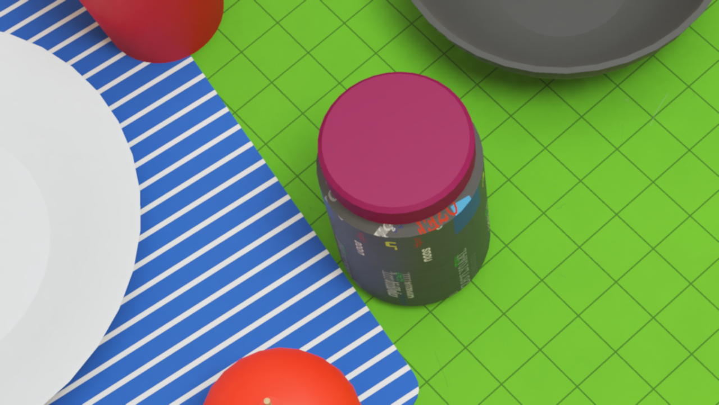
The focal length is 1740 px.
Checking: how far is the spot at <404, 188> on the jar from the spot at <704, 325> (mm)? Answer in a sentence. I'd say 165 millimetres.
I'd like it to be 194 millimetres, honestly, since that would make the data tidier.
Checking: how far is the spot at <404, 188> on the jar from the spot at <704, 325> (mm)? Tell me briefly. Looks like 165 millimetres.
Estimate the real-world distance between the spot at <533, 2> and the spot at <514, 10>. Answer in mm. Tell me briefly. Roughly 10 millimetres in a straight line.
